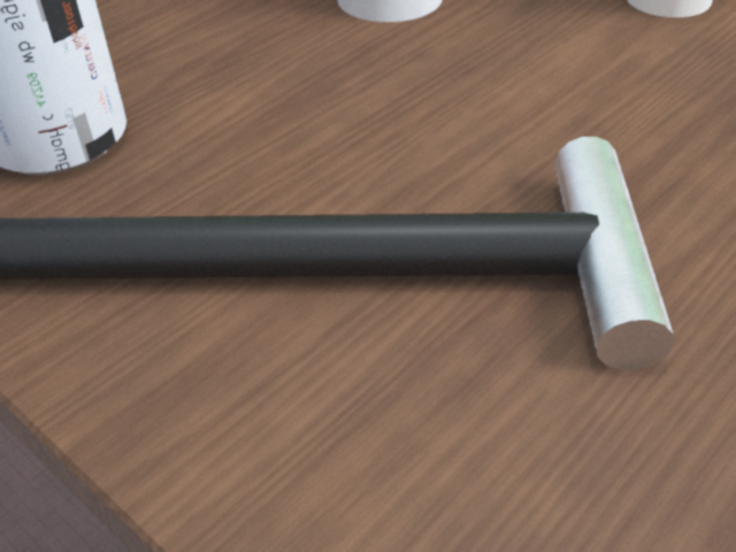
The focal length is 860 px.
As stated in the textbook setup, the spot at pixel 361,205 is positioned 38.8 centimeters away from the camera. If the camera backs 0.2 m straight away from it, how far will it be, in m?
0.588 m.
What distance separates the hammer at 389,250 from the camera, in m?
~0.336 m.
